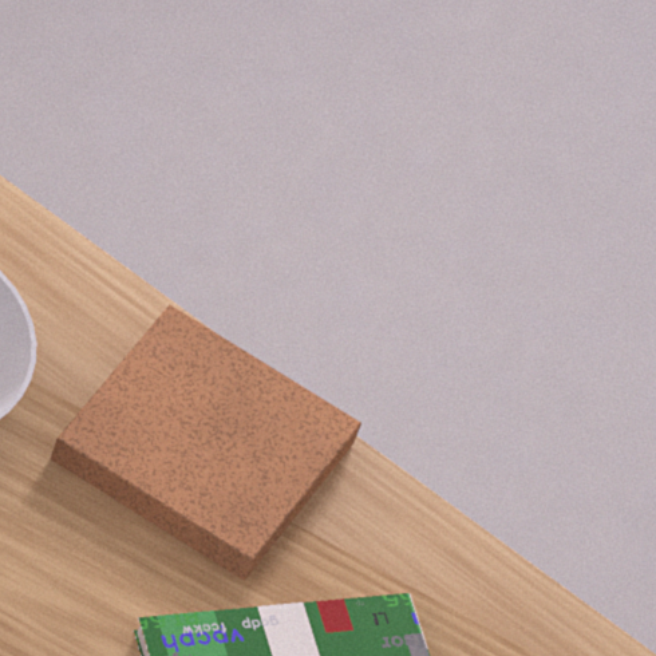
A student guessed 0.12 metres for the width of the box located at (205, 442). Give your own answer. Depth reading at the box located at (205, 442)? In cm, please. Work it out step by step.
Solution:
Actual span ≈ 13.4 cm
Opposite edges: (106, 379), (305, 503)
Span in the image = sqrt((305 - 106)^2 + (503 - 379)^2) = 234 px
Focal length ≈ 6370 px
Distance from the camera = focal length * actual span / span in the image = 6370 * 13.4 / 234 = 364.8 cm
